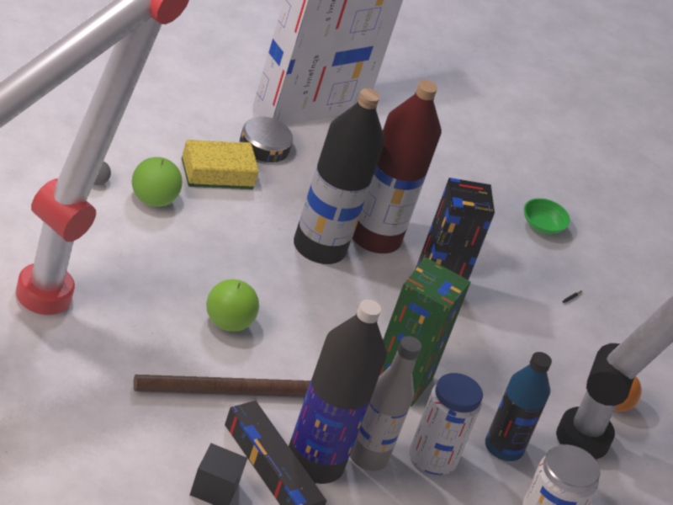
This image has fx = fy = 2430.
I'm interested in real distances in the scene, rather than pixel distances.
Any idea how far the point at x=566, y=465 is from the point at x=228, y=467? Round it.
Approximately 0.5 m
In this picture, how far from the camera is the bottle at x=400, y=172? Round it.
Approximately 3.8 m
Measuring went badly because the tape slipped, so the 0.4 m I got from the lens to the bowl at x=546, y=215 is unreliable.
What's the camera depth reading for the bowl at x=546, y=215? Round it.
Approximately 4 m
